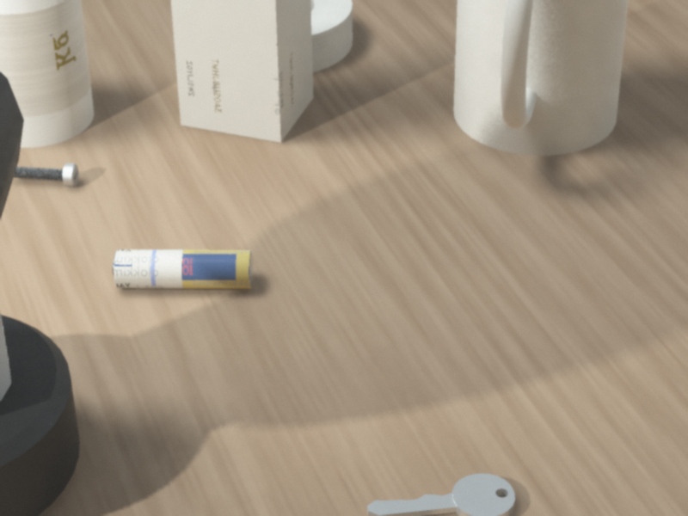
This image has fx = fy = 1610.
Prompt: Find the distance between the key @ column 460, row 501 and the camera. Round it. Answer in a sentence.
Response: The distance from the camera to the key @ column 460, row 501 is 0.5 m.

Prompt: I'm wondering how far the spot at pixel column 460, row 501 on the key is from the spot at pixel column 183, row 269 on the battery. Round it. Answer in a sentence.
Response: The vector from the spot at pixel column 183, row 269 on the battery to the spot at pixel column 460, row 501 on the key has a length of 0.15 m.

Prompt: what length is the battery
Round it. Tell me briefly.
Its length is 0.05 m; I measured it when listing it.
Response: The longest visible dimension of the battery is 0.05 m.

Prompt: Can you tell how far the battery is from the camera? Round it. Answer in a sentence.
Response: The z-distance from the camera to the battery is 0.57 m.

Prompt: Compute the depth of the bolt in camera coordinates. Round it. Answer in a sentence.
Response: The range from the camera to the bolt is 0.64 m.

